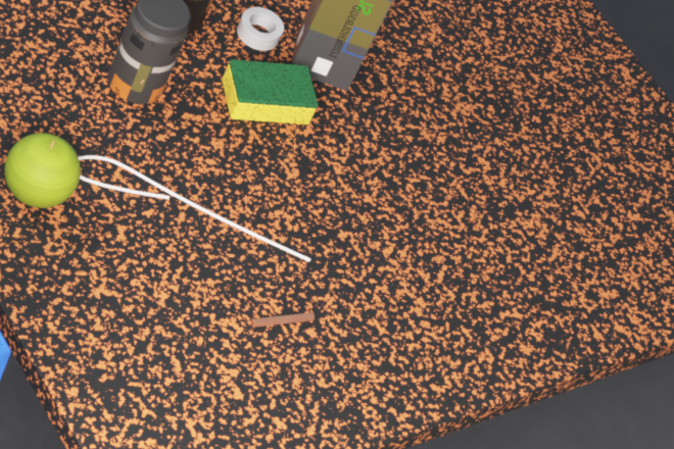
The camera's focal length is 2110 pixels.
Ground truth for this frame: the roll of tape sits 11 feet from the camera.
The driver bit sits 10 feet from the camera.
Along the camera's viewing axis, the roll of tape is 11 feet out.
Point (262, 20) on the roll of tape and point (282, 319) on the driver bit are 2 feet apart.
